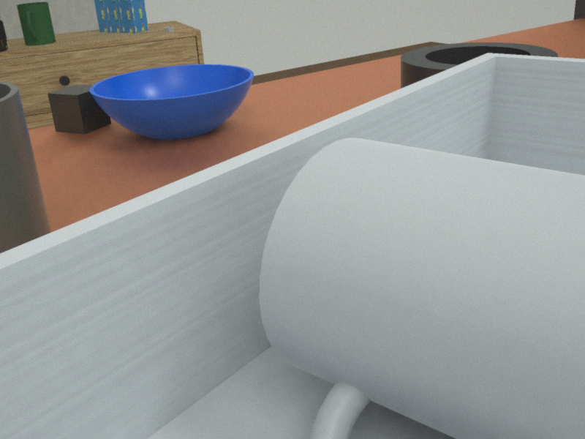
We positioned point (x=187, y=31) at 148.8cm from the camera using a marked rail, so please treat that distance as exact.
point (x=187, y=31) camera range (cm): 148.8
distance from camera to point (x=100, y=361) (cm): 13.9
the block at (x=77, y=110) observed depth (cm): 41.1
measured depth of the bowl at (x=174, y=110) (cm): 36.3
